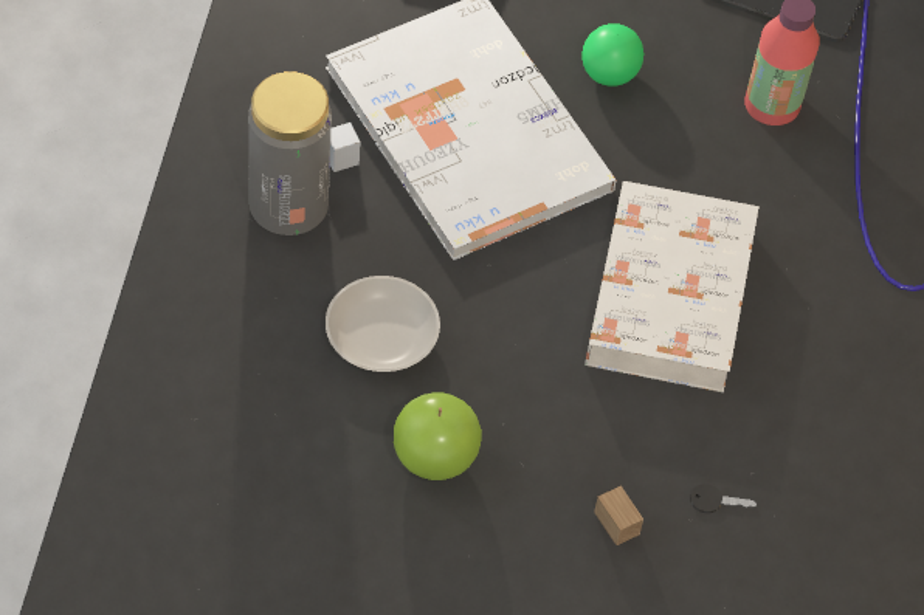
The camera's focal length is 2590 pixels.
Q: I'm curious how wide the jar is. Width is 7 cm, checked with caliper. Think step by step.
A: True size = 7.0 cm (your figure)
Answer: 7.0 cm
